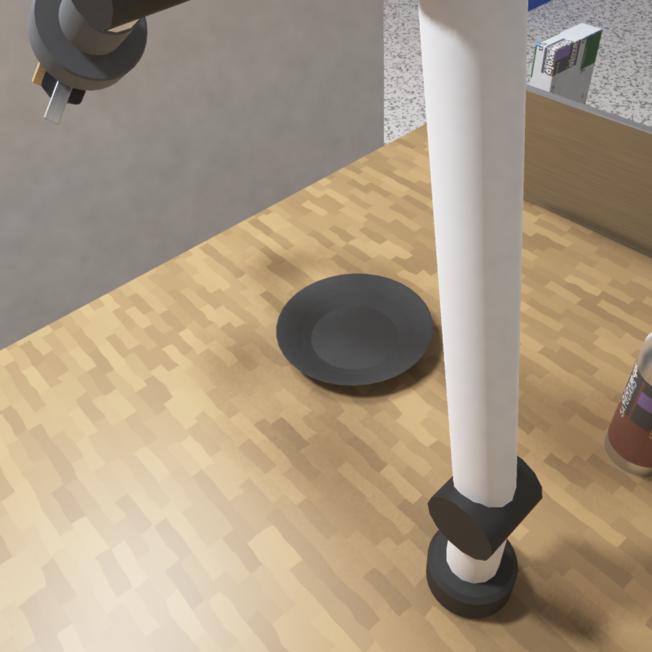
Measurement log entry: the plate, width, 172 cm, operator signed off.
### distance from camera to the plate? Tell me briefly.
The plate sits about 734 millimetres away.

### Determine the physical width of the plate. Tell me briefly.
I think there's been a mix-up: it looks like 172 millimetres, not 172 cm.

